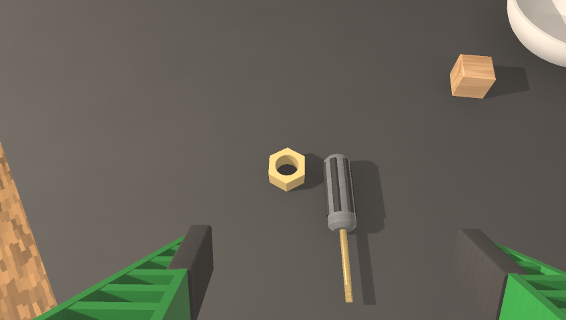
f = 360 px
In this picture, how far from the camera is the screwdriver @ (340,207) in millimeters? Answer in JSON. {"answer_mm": 237}
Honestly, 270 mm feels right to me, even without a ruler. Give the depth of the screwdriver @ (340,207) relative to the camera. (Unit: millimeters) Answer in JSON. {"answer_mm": 237}
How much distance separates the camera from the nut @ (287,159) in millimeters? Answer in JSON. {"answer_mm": 271}
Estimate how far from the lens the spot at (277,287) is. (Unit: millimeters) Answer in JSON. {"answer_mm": 232}
